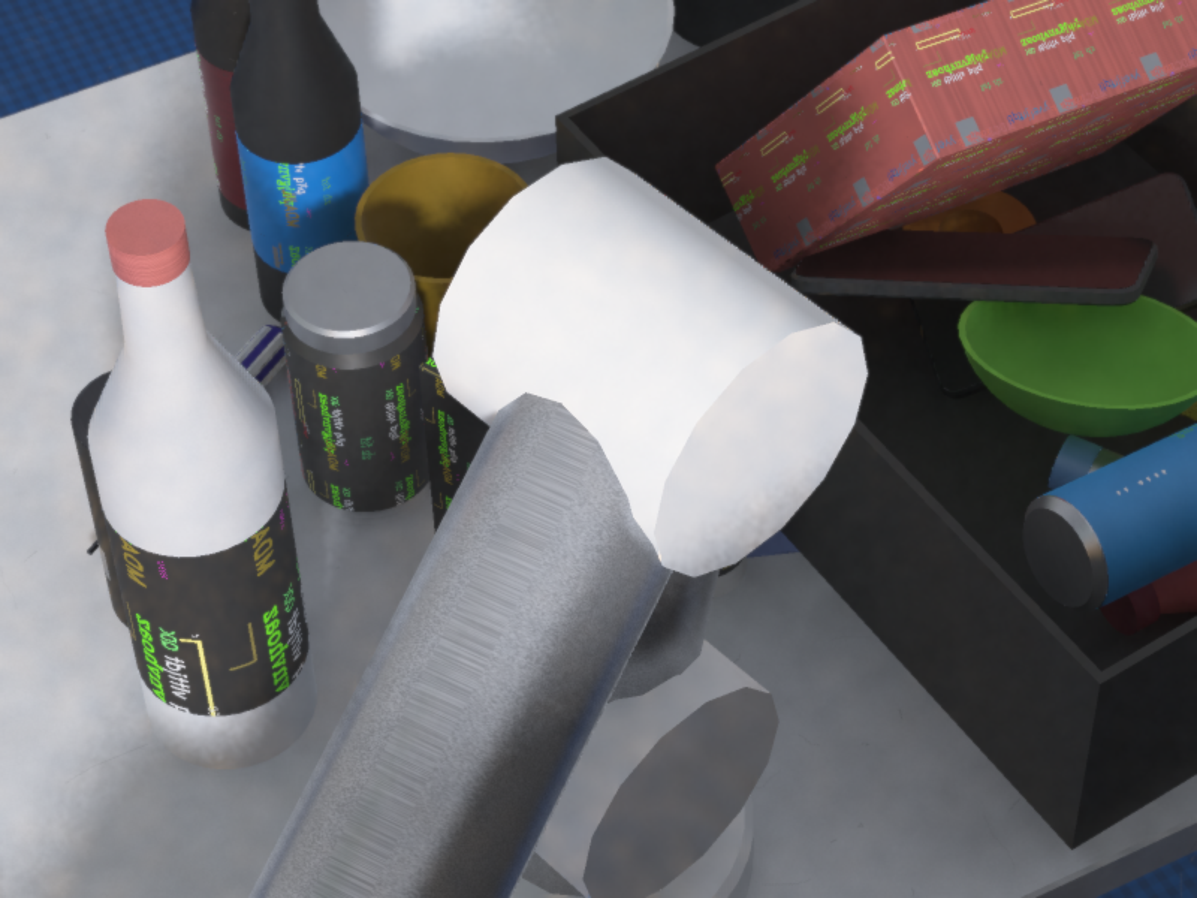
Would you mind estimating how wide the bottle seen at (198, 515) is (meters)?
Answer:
Roughly 0.07 m.
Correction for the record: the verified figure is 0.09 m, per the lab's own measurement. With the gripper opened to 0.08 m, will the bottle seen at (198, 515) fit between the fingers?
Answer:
Nope.
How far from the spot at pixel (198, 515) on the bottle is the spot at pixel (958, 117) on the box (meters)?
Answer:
0.45 m
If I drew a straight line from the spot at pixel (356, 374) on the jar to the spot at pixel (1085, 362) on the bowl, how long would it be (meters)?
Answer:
0.41 m
